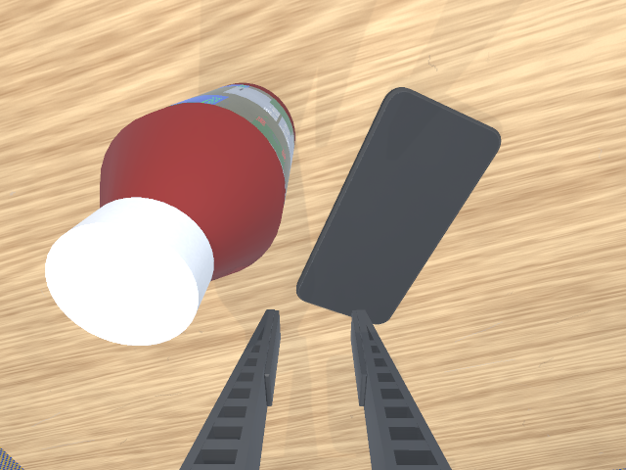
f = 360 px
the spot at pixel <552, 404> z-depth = 32 centimetres.
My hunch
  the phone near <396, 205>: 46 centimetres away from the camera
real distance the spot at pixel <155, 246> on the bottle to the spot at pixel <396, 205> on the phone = 18 centimetres.
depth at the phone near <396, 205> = 22 centimetres.
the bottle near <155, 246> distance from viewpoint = 7 centimetres.
